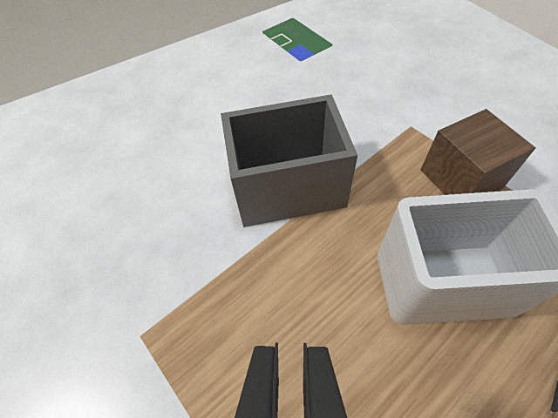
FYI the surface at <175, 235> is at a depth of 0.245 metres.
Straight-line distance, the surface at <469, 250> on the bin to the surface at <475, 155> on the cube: 0.06 metres.
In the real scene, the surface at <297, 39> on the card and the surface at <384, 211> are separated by 0.218 metres, point to point.
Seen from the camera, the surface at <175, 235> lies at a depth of 0.245 metres.
